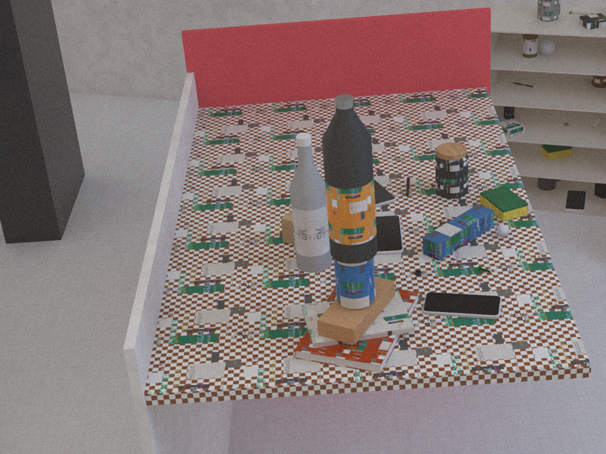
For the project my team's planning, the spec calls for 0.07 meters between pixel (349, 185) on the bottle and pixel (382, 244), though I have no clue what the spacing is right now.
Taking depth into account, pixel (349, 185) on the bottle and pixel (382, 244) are 0.48 meters apart.
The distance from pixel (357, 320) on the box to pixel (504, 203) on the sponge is 0.59 meters.
